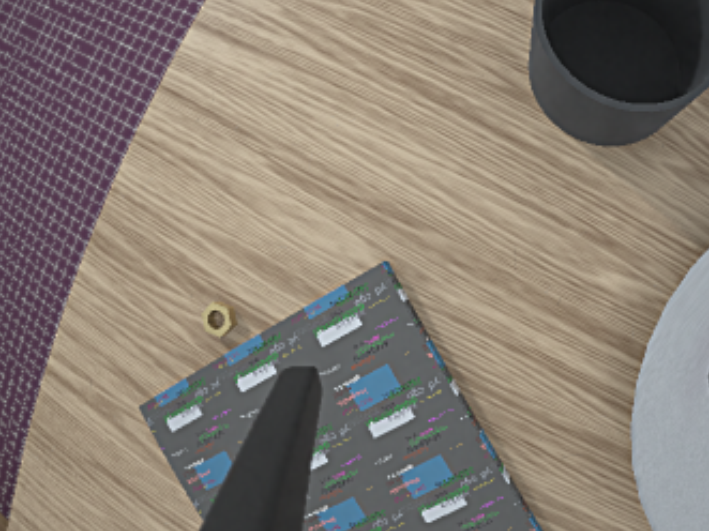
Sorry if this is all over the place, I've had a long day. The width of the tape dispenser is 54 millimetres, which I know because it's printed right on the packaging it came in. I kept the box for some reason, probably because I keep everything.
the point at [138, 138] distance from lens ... 344 millimetres
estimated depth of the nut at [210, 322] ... 327 millimetres
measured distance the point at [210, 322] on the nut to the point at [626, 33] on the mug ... 262 millimetres
